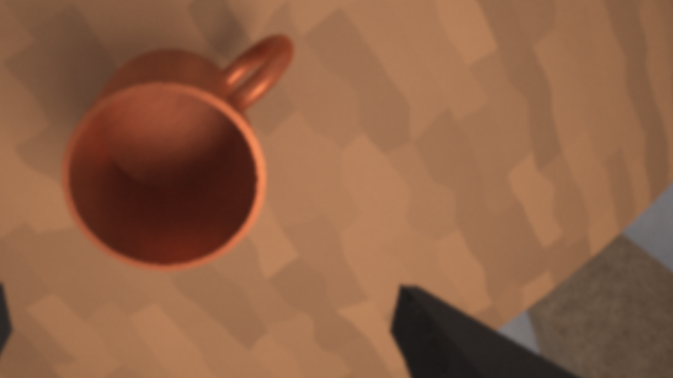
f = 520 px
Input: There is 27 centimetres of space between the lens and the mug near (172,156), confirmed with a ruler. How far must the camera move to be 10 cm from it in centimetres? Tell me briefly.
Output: That comes to 17 cm.
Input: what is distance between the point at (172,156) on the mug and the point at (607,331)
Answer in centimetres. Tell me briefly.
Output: 121.3 cm
